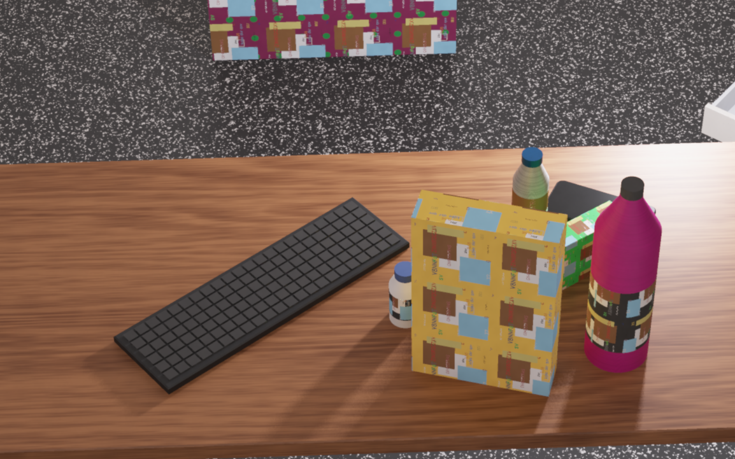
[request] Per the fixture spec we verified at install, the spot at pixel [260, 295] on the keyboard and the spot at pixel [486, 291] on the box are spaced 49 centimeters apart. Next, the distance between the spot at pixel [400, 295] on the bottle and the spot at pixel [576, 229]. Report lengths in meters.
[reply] Roughly 0.34 m.
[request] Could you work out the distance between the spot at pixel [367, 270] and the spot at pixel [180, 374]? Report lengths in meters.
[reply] Roughly 0.41 m.
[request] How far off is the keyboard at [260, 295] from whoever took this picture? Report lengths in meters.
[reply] Roughly 3.53 m.
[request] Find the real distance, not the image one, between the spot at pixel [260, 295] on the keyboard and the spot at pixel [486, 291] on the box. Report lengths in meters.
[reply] 0.49 m.
